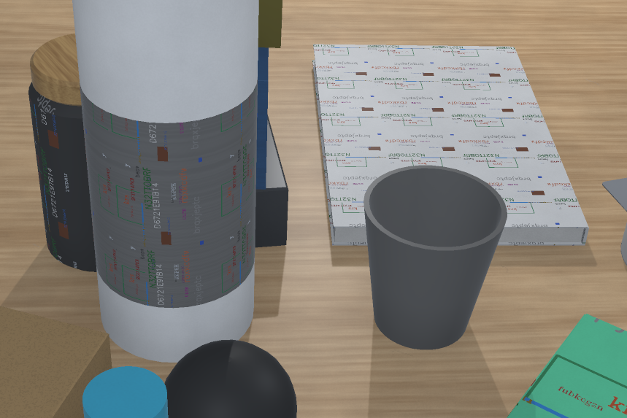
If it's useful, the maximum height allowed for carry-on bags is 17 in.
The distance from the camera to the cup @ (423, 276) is 23 in.
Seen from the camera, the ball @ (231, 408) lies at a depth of 20 in.
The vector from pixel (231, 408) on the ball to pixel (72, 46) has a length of 9 in.
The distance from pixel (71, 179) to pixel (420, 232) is 8 in.
